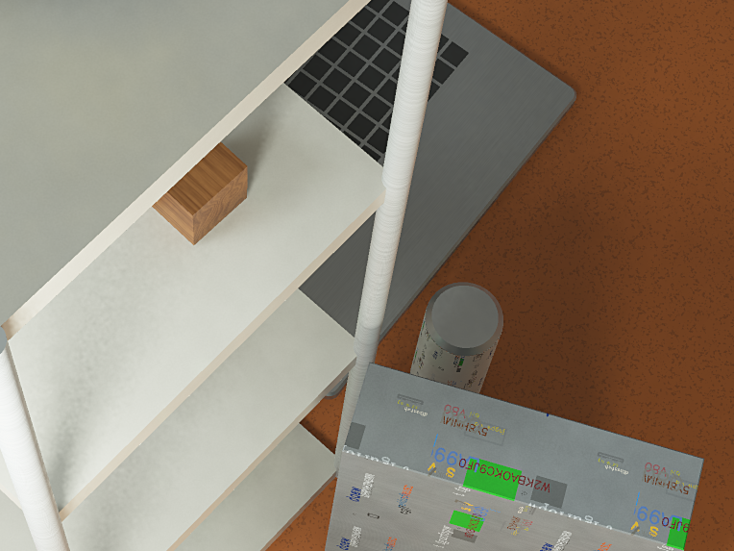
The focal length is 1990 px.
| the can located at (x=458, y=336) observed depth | 1331mm. |
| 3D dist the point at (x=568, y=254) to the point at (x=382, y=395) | 416mm. |
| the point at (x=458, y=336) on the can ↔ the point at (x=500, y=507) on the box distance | 227mm. |
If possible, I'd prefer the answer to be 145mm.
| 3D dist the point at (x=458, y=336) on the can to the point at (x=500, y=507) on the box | 227mm. |
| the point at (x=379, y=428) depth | 1116mm. |
